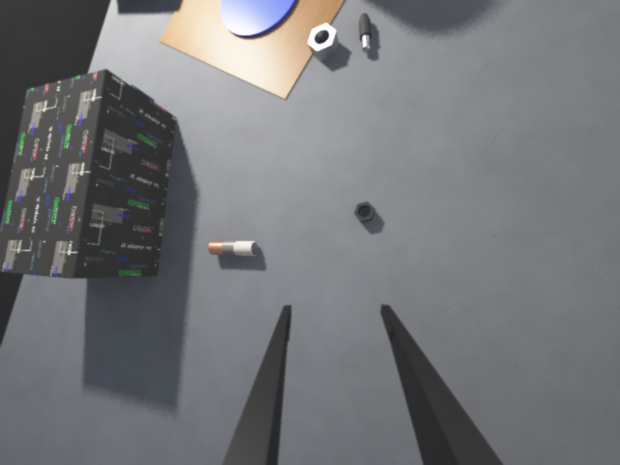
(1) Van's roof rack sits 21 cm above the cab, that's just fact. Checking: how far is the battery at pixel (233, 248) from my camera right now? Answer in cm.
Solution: Around 25.8 cm
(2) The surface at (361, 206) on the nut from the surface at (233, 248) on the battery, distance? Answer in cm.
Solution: Around 13 cm
